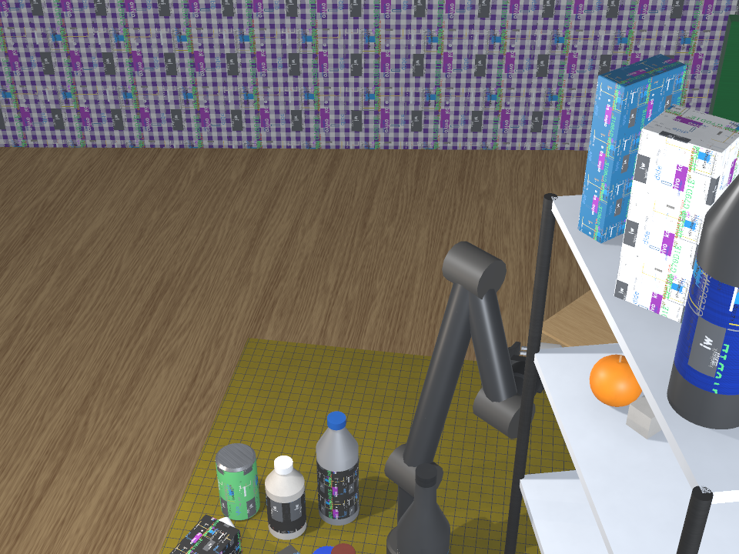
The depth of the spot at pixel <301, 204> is 425.6 centimetres.
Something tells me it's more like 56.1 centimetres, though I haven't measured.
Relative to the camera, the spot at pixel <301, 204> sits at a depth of 425.6 centimetres.
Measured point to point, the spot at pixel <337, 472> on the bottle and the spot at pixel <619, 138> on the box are 81.1 centimetres apart.
